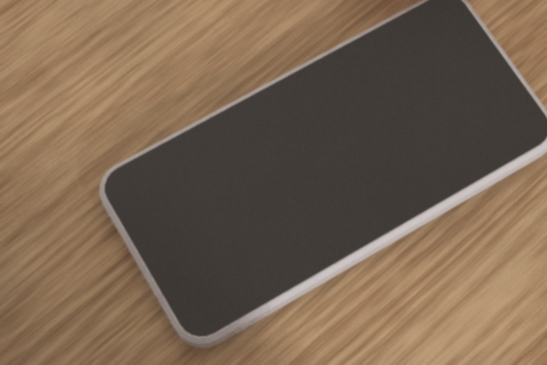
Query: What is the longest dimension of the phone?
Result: My estimate is 0.147 metres.
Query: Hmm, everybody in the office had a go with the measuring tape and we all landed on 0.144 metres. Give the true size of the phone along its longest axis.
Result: 0.144 metres end to end.
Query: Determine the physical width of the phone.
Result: 0.07 metres
